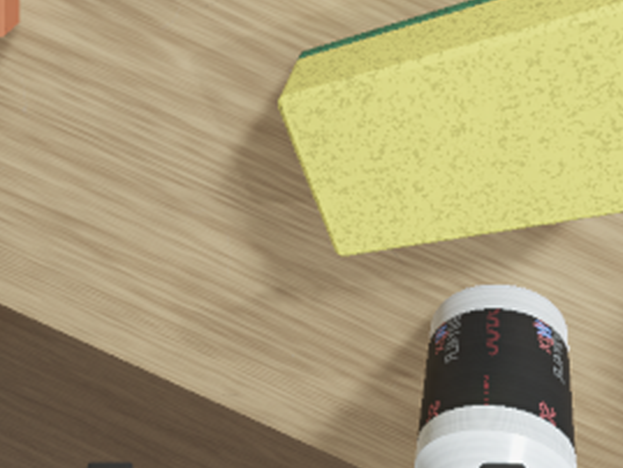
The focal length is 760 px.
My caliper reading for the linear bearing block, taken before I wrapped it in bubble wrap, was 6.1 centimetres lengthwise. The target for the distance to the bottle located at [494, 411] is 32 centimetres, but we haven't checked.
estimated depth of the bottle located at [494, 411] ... 27.9 centimetres
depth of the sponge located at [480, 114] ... 24.8 centimetres
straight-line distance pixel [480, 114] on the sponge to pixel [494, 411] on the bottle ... 10.3 centimetres
